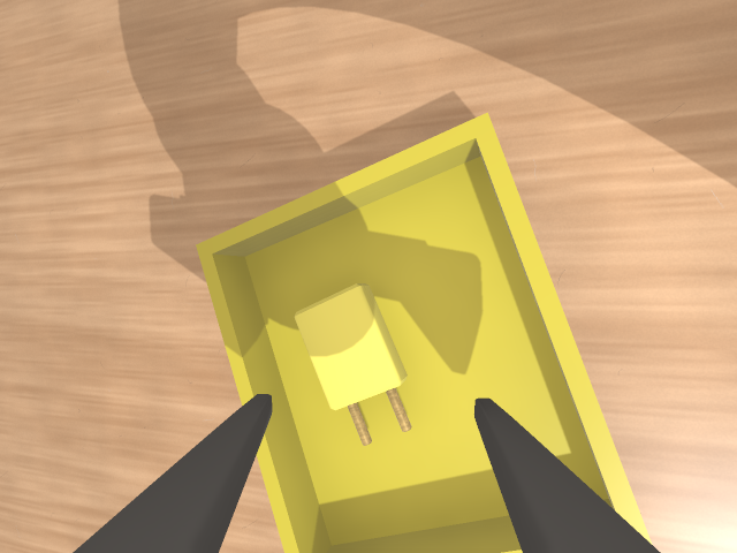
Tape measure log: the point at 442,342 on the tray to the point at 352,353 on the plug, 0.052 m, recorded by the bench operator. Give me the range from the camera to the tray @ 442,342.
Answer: 0.255 m.
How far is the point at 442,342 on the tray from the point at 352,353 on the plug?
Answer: 0.052 m.
